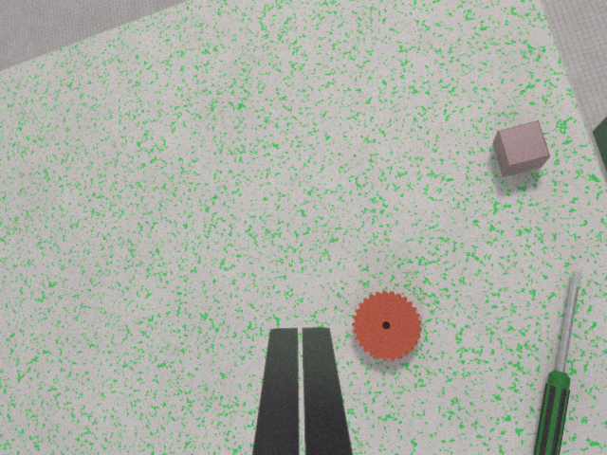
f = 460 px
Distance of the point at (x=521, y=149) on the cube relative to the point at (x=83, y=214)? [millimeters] About 365 millimetres apart.
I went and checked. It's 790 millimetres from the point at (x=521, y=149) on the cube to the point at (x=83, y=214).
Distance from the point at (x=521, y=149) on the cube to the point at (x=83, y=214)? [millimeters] 790 millimetres, as you mentioned.
